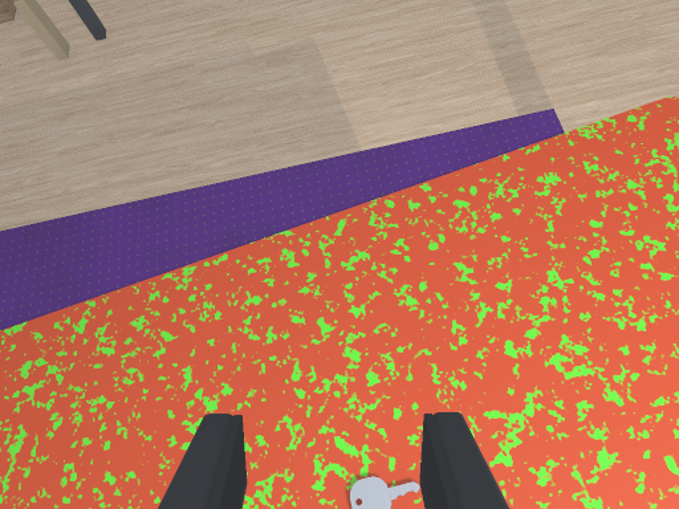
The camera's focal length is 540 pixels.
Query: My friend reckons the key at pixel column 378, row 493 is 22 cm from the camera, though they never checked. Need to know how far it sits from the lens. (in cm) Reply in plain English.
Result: Roughly 33.3 cm.
